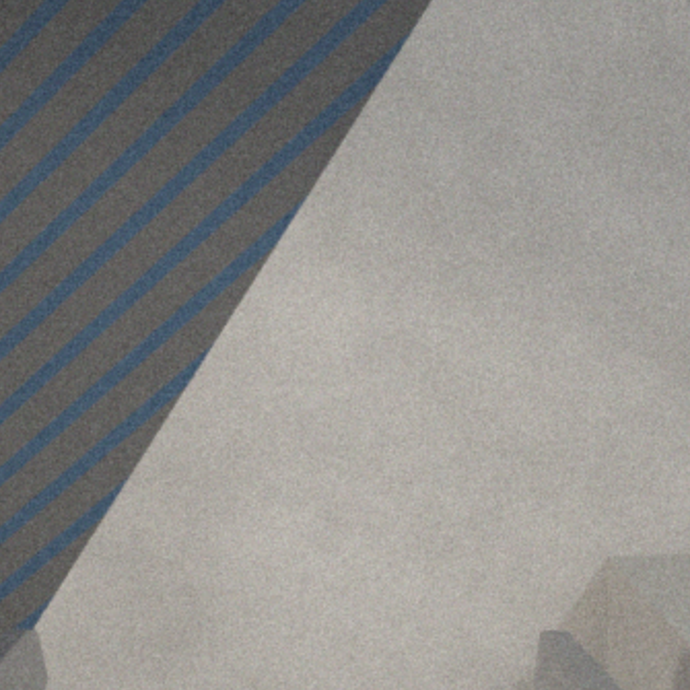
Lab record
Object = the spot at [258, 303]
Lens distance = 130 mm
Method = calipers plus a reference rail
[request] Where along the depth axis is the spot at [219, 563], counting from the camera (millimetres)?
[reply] 134 mm.
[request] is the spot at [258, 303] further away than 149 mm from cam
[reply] Nope.
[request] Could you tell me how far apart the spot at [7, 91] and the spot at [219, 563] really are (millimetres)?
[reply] 114 mm.
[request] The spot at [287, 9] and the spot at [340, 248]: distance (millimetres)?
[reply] 48 mm.
